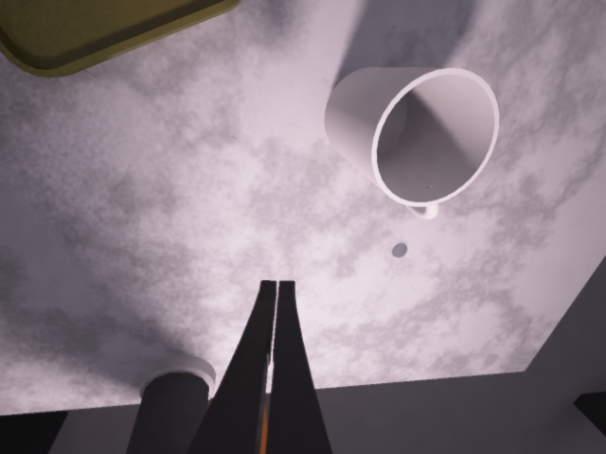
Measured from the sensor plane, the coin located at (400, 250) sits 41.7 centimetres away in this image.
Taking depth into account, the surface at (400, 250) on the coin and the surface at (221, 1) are 34.3 centimetres apart.
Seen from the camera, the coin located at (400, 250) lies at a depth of 41.7 centimetres.
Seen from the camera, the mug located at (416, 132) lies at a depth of 31 centimetres.
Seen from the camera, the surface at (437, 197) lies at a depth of 23.5 centimetres.
